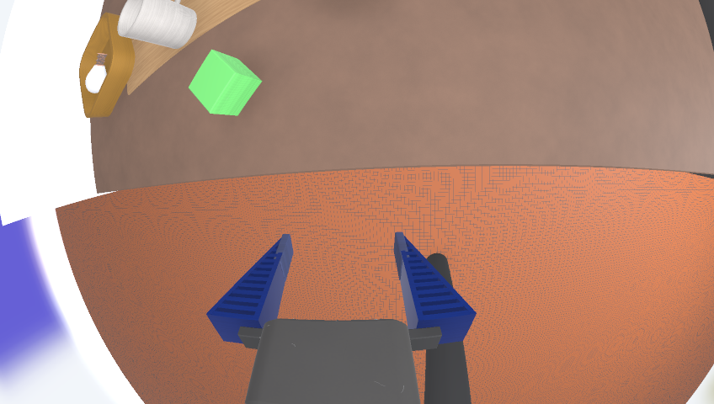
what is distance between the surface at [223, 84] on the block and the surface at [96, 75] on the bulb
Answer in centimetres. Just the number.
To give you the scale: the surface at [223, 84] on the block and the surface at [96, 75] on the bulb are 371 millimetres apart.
37.1
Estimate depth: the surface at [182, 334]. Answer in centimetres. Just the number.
136.8
